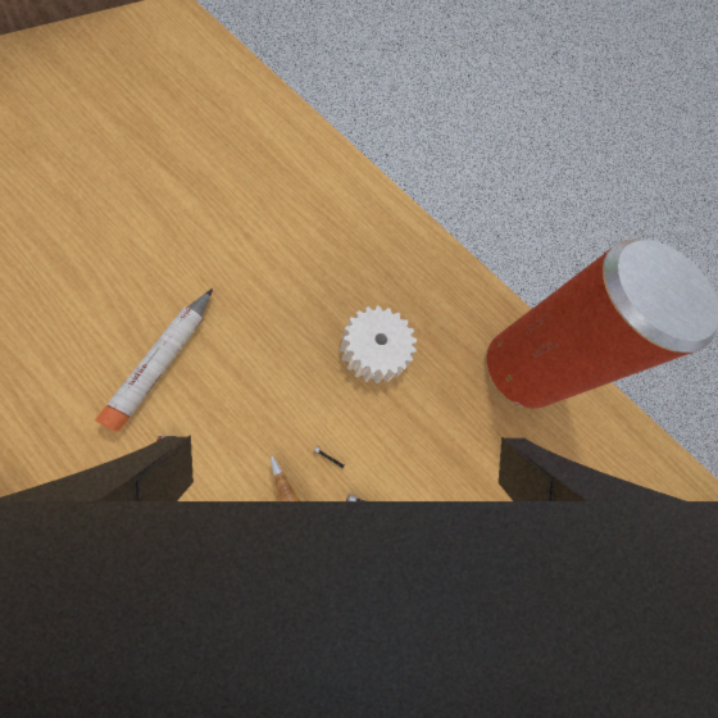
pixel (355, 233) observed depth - 31 centimetres
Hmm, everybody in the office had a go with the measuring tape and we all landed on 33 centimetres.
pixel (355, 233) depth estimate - 33 centimetres
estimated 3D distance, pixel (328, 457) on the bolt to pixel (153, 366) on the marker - 13 centimetres
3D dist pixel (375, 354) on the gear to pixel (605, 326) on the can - 14 centimetres
